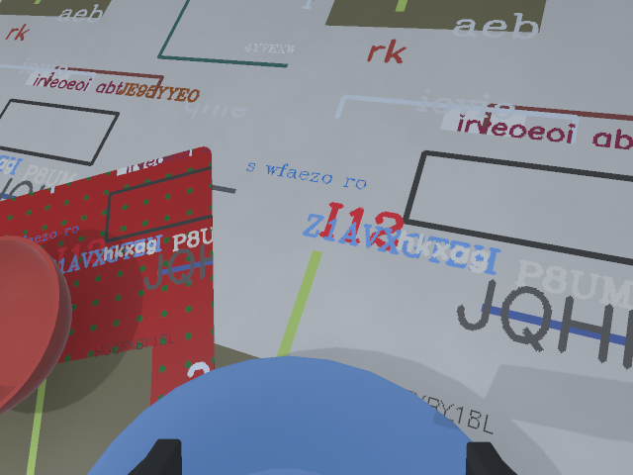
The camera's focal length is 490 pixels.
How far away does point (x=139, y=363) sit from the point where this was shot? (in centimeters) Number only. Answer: 28.2
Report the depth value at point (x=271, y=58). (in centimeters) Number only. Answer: 35.1
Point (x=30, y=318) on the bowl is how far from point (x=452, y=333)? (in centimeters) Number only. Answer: 26
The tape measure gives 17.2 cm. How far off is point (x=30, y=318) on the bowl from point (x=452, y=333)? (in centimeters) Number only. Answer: 17.2
